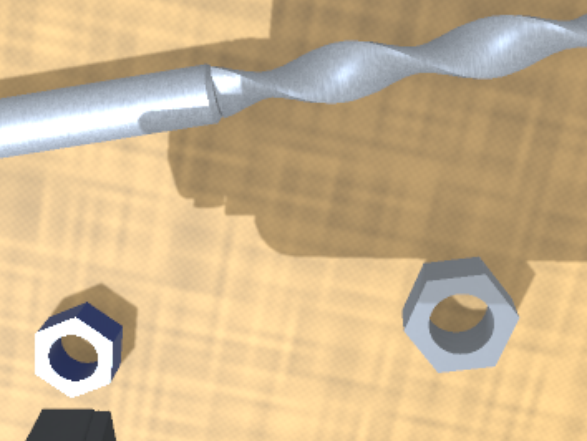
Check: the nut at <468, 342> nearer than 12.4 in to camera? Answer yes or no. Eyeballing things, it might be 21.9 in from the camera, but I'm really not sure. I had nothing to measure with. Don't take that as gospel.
yes
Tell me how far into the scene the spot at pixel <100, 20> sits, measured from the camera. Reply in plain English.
Maybe 5.6 in.
